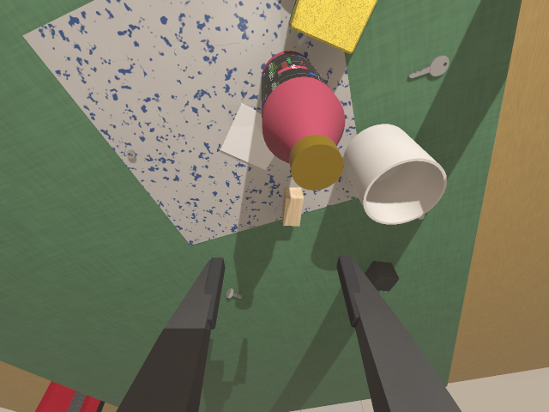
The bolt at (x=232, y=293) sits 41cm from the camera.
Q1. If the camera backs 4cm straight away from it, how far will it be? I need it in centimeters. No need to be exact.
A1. 45

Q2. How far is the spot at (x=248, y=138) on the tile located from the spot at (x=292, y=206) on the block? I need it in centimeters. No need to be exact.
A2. 9

